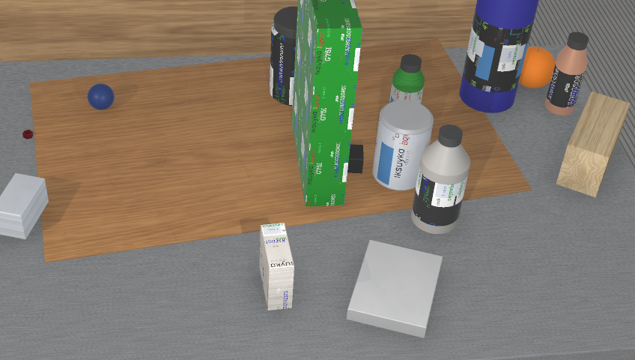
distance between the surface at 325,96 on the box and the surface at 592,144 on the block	41 centimeters
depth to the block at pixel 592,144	135 centimeters
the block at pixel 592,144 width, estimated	6 centimeters
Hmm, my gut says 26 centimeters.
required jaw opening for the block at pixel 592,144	6 centimeters
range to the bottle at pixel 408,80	143 centimeters
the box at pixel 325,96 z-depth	121 centimeters
